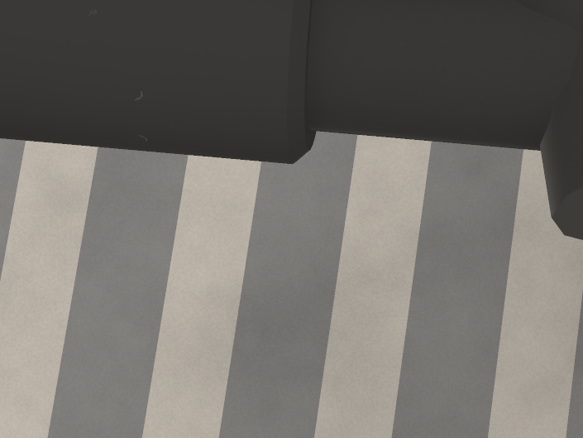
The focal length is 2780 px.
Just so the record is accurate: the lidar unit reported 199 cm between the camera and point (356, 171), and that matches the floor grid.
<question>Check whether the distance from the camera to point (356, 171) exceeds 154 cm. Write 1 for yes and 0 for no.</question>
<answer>1</answer>
